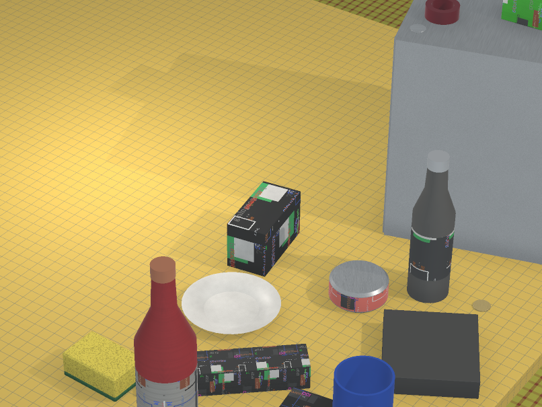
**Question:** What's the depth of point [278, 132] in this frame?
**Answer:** 2.8m

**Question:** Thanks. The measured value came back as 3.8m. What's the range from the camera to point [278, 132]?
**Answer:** 3.8m

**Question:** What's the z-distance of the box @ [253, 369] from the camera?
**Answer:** 3m

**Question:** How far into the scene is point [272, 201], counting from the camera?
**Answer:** 3.4m

